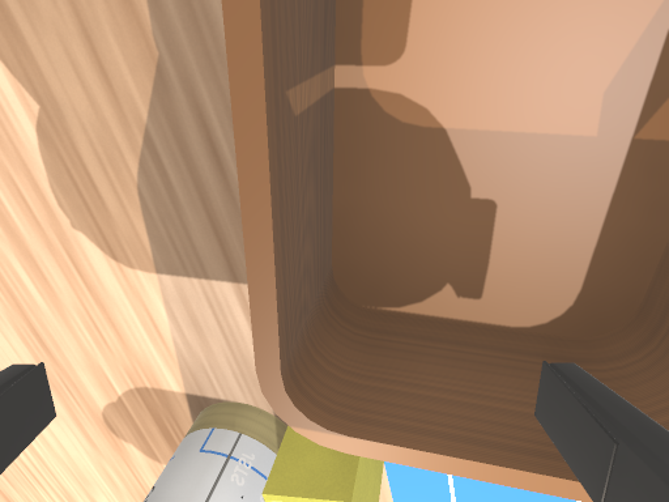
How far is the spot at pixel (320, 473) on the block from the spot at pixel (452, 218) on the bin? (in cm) Around 9.4 centimeters.
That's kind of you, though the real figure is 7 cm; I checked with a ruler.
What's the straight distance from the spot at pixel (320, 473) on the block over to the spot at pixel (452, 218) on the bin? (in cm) It comes to 7 centimeters.
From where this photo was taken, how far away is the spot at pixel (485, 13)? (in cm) The camera is 7.5 centimeters from the spot at pixel (485, 13).
